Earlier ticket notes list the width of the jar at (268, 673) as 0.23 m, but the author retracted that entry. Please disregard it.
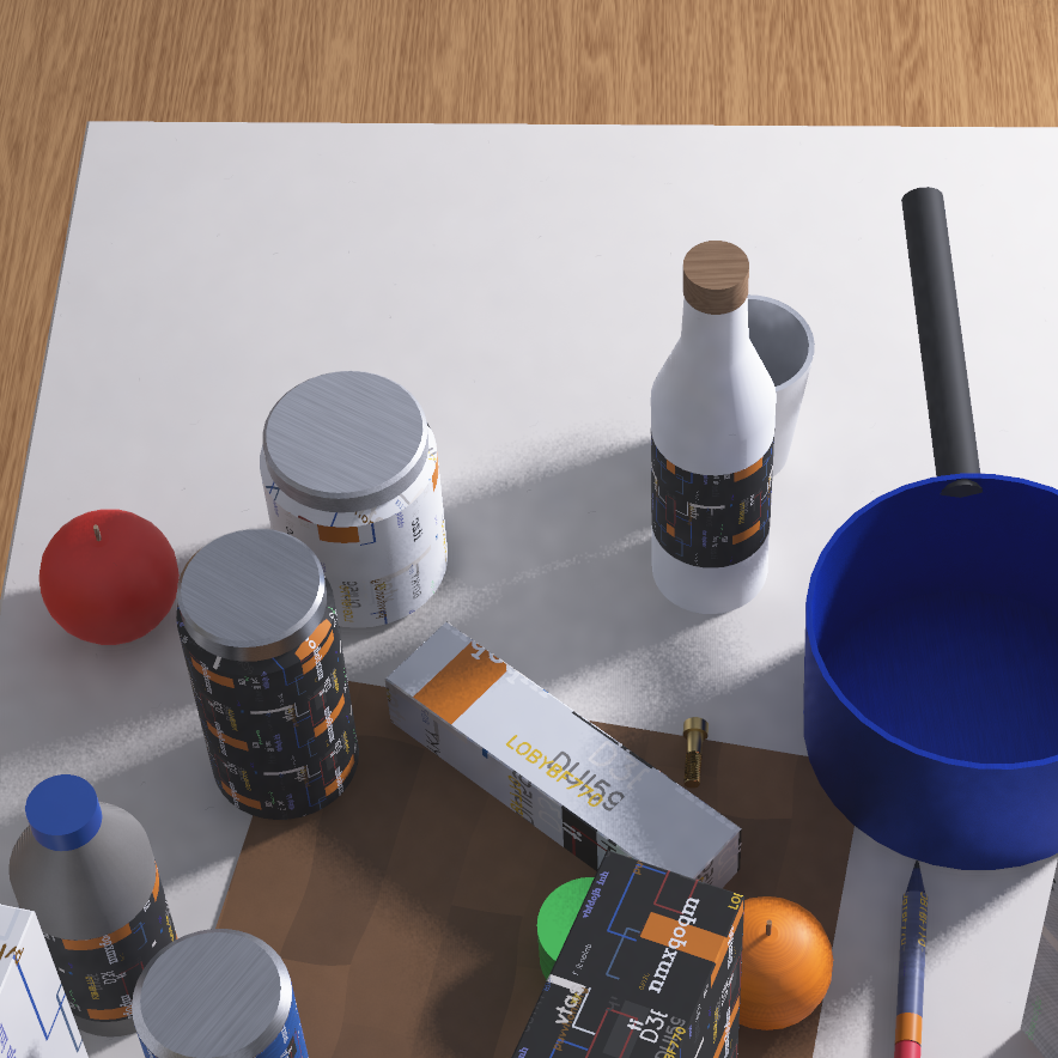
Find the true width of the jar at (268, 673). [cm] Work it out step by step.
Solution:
Distance ≈ 127.6 cm
Edges: (192, 686), (344, 661)
Size in pixels = √((344 - 192)² + (686 - 661)²) = 154 px
Focal length ≈ 2800 px
Real size = distance · size in pixels / focal length = 127.6 · 154 / 2800 = 7.0 cm
